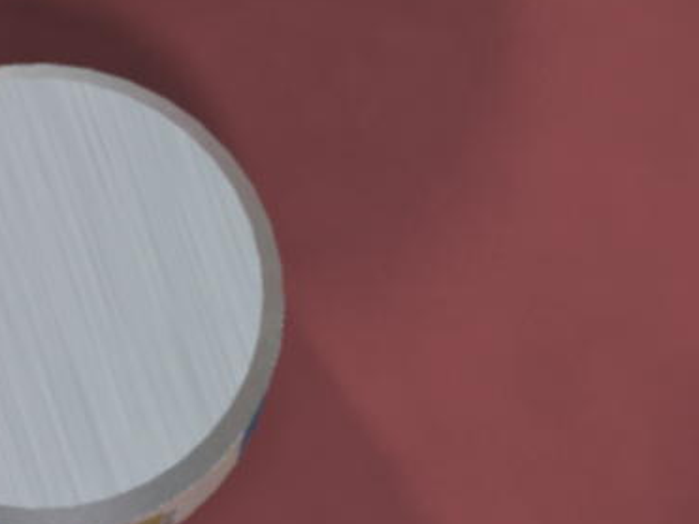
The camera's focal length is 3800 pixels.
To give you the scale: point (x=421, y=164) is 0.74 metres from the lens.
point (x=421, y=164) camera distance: 0.74 metres
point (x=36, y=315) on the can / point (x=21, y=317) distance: 0.003 metres
